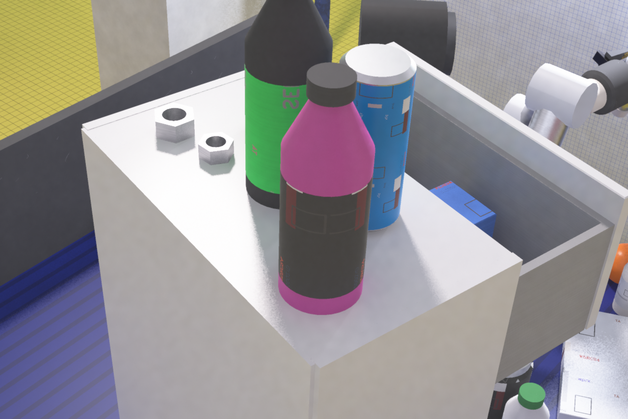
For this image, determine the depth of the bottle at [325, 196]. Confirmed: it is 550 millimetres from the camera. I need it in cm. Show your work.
Distance from the camera ~ 55.0 cm (given)
There's nothing to calculate: the depth is 55.0 cm.
